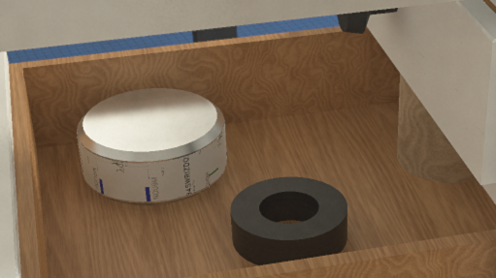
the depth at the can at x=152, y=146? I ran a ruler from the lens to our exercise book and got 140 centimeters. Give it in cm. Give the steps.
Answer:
Physical span ≈ 8.2 cm
Endpoints: (80, 151), (225, 142)
Span in the image = √((225 − 80)² + (151 − 142)²) = 145 px
Focal length ≈ 1130 px
Distance = focal length × physical span / span in the image = 1130 × 8.2 / 145 = 63.9 cm
